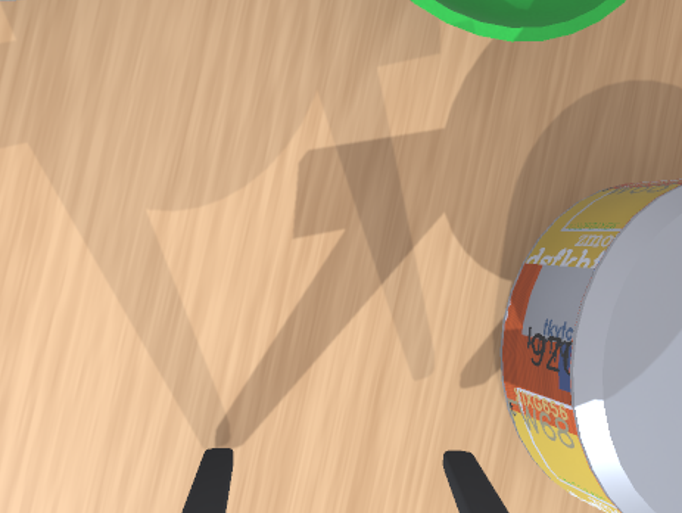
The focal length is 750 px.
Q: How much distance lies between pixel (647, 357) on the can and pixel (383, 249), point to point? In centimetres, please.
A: 6.1 cm
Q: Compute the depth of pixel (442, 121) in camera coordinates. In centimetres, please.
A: 18.2 cm
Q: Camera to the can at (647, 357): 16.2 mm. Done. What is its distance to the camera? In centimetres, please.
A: 16.2 mm can't be right. It looks like about 16.2 cm.
